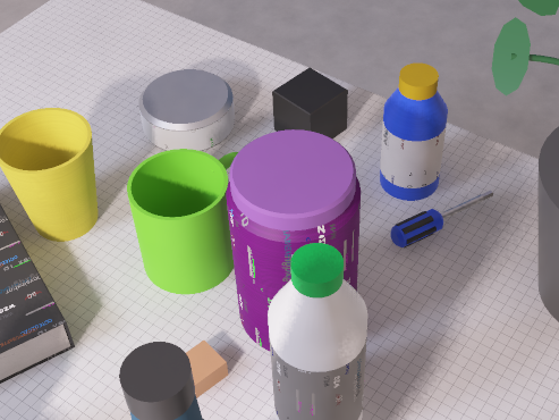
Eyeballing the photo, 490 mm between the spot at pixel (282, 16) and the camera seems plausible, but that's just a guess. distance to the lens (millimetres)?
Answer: Approximately 2092 mm.
